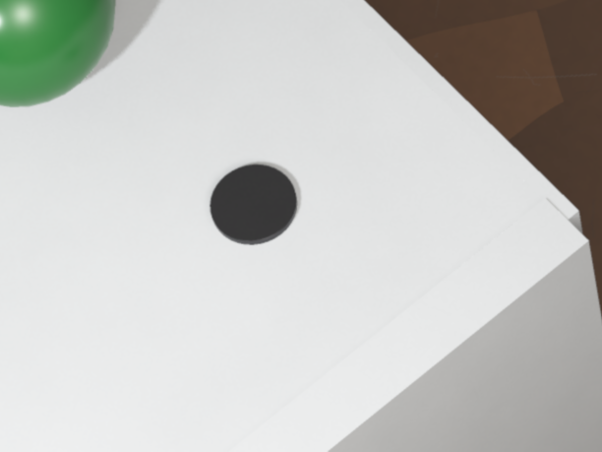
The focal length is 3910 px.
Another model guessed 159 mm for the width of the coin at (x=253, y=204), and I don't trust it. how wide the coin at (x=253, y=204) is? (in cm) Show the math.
Depth ≈ 89.2 cm
Edges: (210, 204), (296, 204)
Span in the image = 296 - 210 = 86 px
Actual span = depth · span in the image / focal length = 89.2 · 86 / 3910 = 2.0 cm
